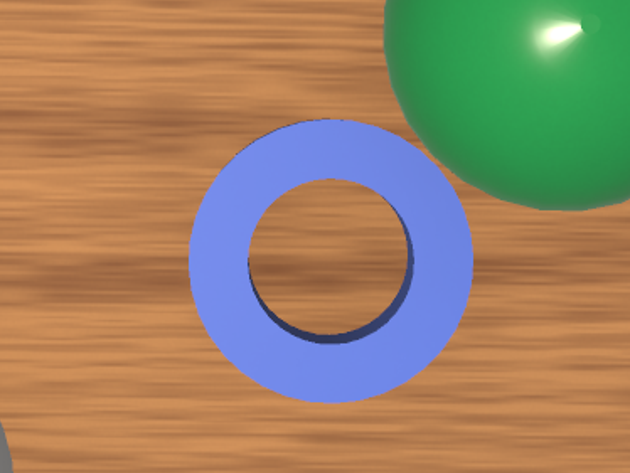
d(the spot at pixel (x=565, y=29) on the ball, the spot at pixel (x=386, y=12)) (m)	0.041
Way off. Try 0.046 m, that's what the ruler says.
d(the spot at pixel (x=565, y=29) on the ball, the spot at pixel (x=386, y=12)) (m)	0.046
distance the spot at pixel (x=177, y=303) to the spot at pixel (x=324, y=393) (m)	0.043
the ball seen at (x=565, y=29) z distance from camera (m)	0.421
